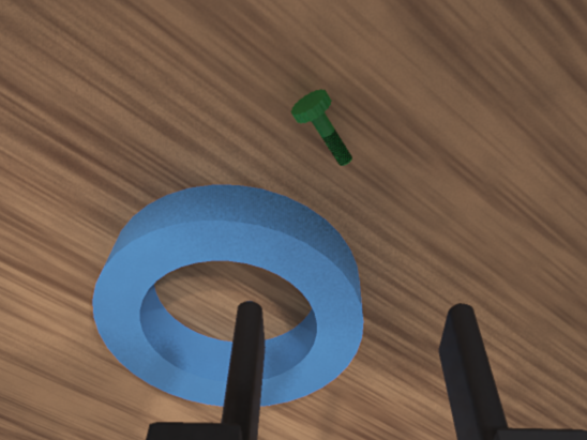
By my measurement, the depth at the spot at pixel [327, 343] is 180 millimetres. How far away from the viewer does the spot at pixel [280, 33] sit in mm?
137 millimetres.
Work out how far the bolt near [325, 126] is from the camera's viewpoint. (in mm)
144 millimetres.
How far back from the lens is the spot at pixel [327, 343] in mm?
180 millimetres.
